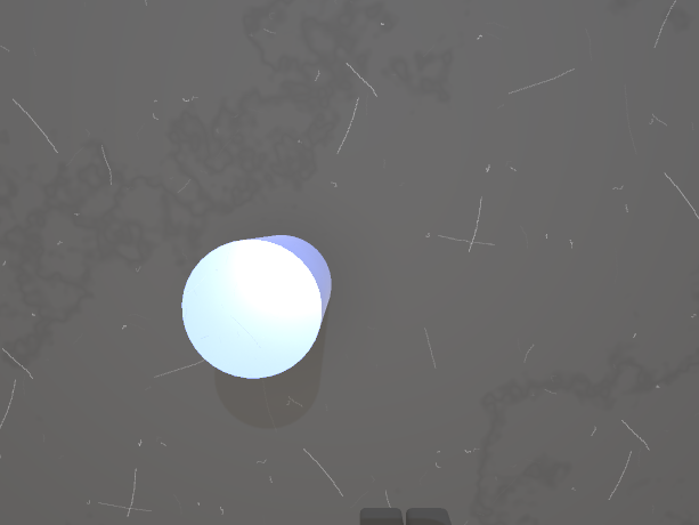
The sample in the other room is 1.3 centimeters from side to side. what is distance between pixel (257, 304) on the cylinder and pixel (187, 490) 15.2 centimeters.
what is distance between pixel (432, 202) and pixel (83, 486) 25.2 centimeters.
